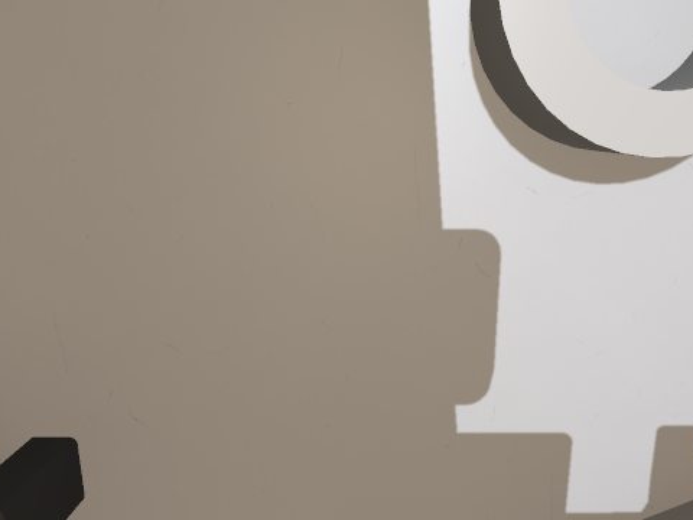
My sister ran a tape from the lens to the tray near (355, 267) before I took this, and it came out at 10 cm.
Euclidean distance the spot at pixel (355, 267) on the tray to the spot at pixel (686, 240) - 6 cm
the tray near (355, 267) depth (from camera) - 10 cm
